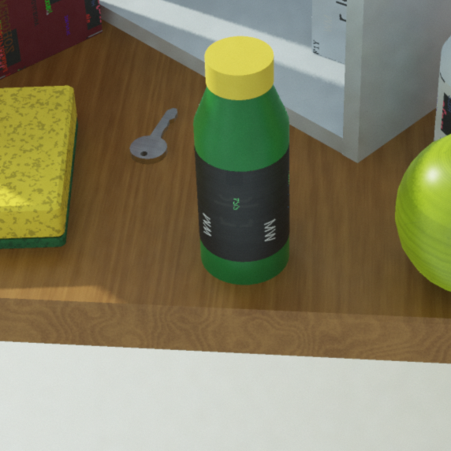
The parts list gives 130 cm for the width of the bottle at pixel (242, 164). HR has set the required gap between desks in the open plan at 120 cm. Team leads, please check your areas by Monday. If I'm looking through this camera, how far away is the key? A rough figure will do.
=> 73 cm
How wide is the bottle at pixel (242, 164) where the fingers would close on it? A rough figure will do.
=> I think there's been a mix-up: it looks like 4 cm, not 130 cm.
